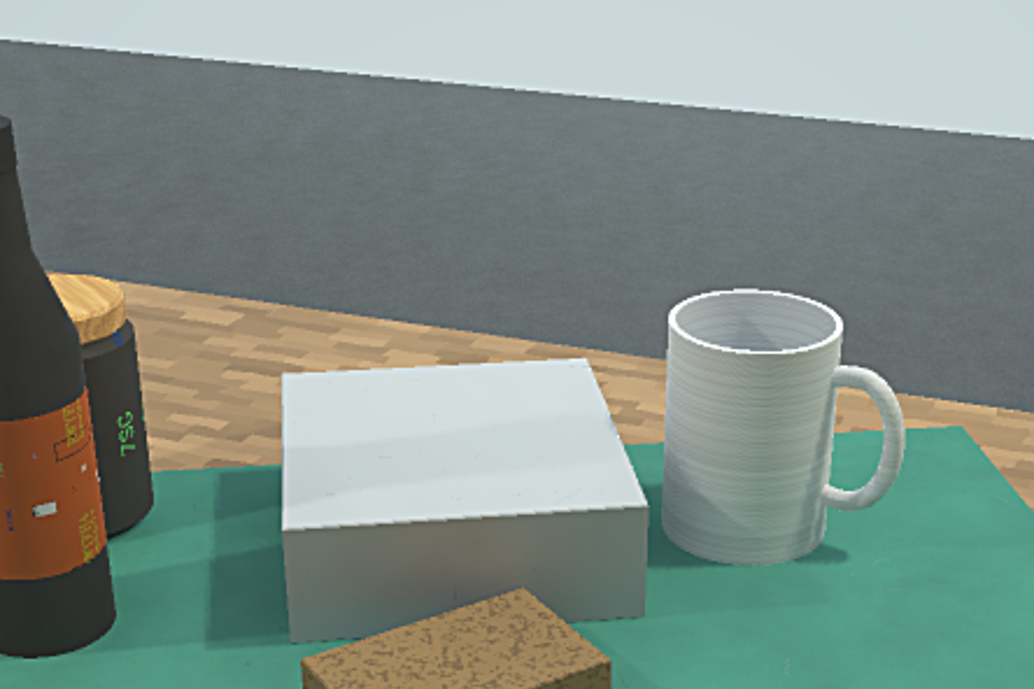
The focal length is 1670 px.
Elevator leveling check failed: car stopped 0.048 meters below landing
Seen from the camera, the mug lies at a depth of 0.782 meters.
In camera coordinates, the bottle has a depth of 0.684 meters.
